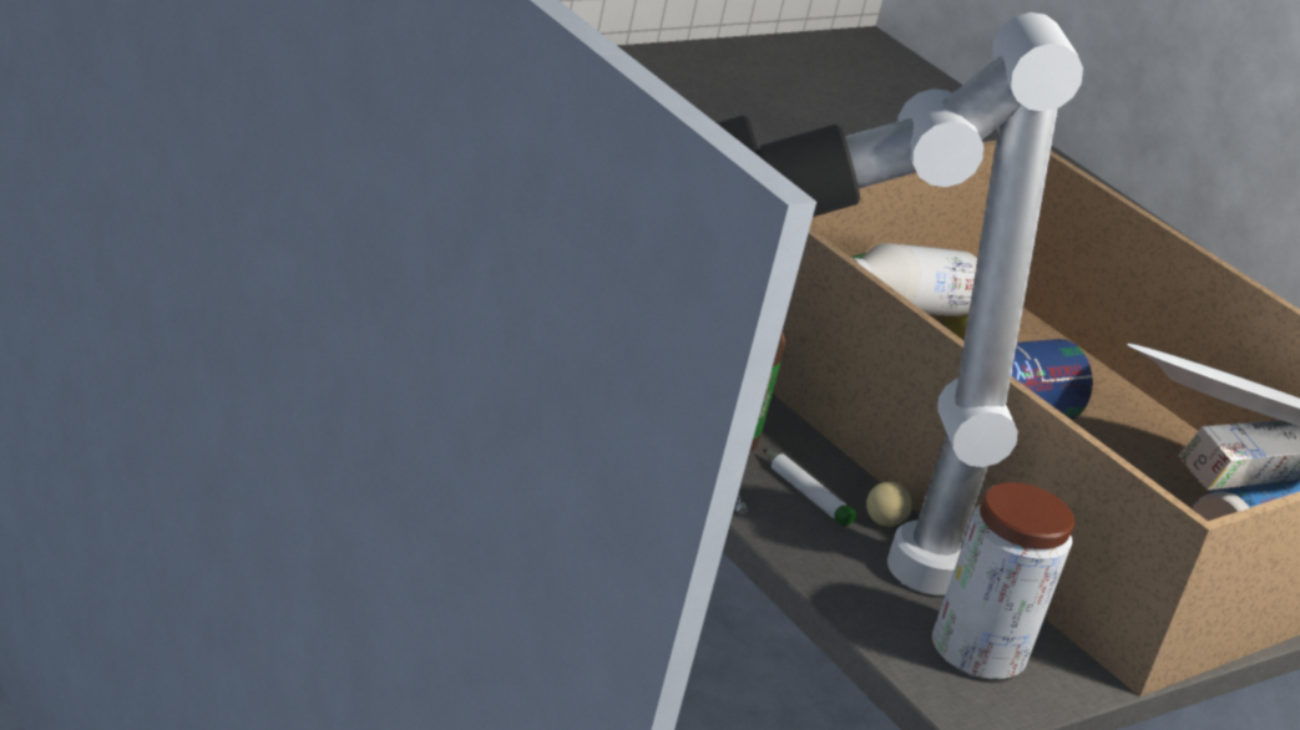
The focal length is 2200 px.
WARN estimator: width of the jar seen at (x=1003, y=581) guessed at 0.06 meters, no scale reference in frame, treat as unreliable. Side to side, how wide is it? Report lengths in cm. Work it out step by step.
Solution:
Distance ≈ 175.2 cm
Opposite edges: (956, 563), (1050, 598)
Size in pixels = √((1050 − 956)² + (598 − 563)²) = 100 px
Real size = distance × size in pixels ÷ focal length = 175.2 × 100 ÷ 2200 = 8.0 cm
